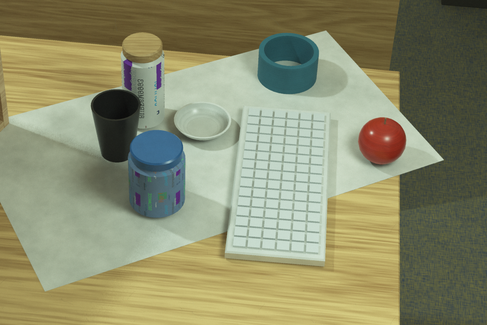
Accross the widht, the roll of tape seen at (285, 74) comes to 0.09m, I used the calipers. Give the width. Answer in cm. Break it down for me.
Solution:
Actual size = 9.0 cm (given)
So the width is 9.0 cm.
